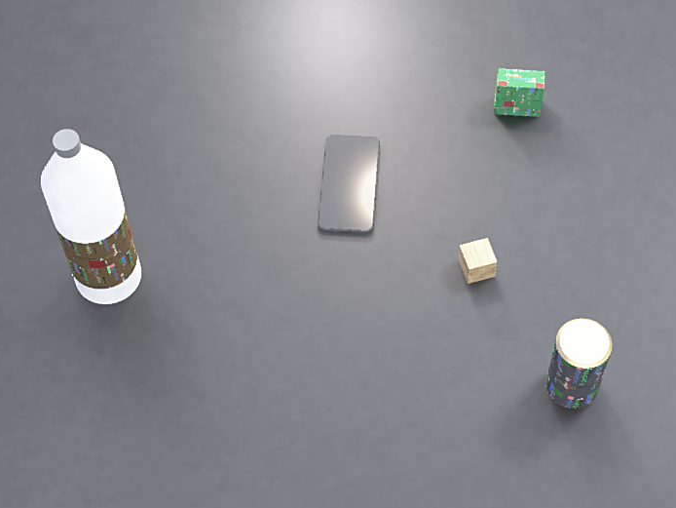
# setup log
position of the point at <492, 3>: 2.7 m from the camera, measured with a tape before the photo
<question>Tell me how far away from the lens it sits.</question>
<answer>2.7 m from the camera.</answer>
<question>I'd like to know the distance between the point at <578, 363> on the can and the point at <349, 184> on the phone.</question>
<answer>0.56 m</answer>
